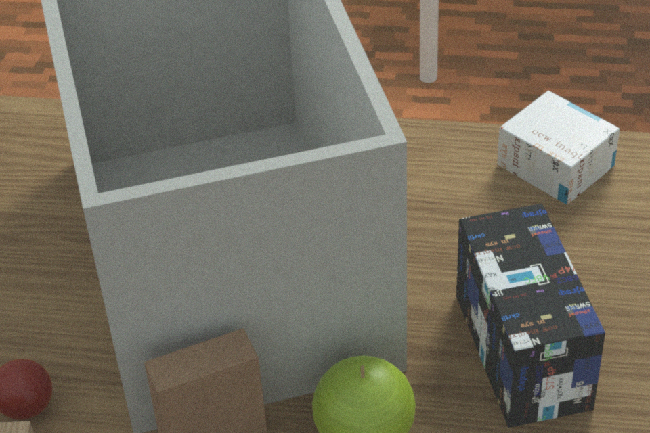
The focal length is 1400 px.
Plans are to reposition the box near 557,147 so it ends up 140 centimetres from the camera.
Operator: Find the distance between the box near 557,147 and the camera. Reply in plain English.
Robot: Measured from the camera, the box near 557,147 is 111.3 centimetres away.
